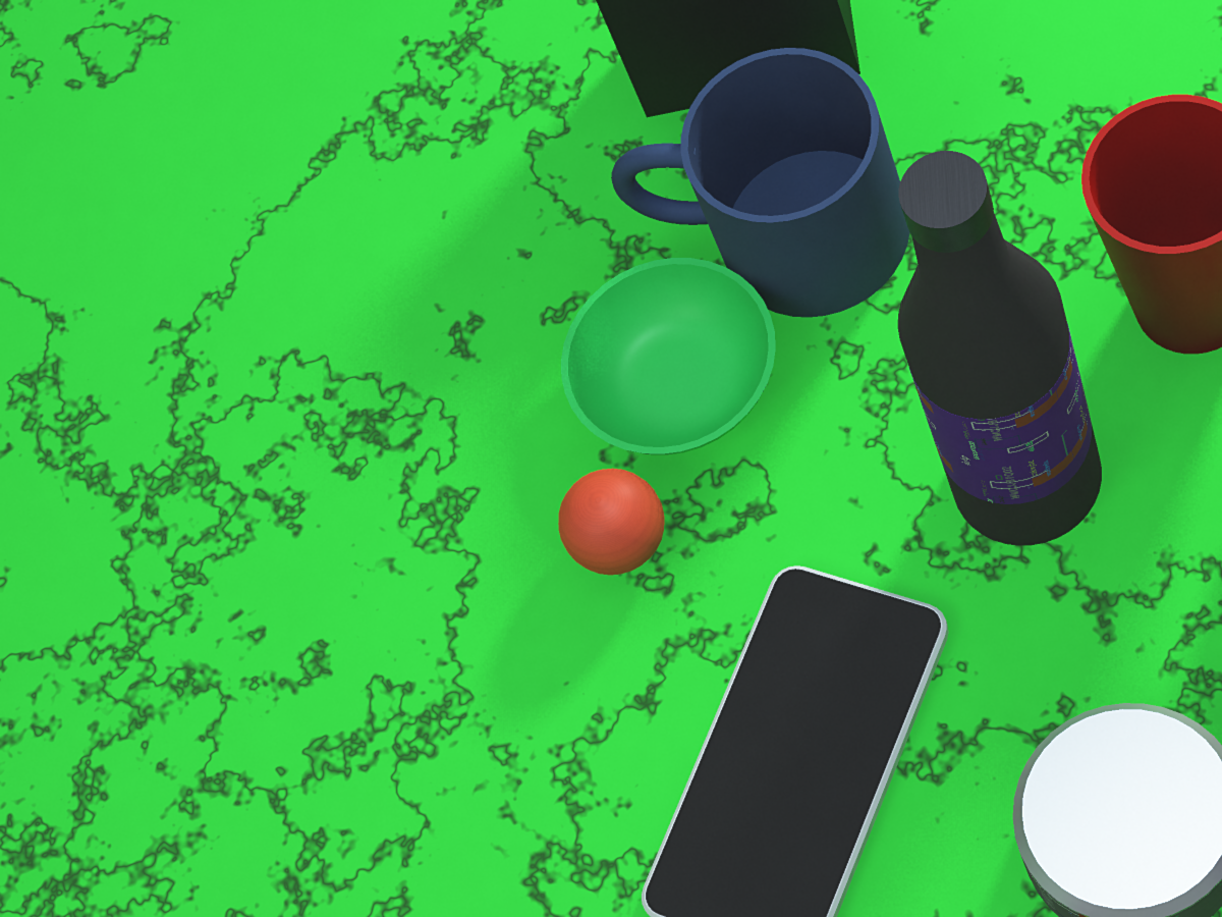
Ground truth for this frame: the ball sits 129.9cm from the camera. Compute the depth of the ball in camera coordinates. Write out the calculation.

Distance = 129.9 cm, as given
Answer: 129.9 cm
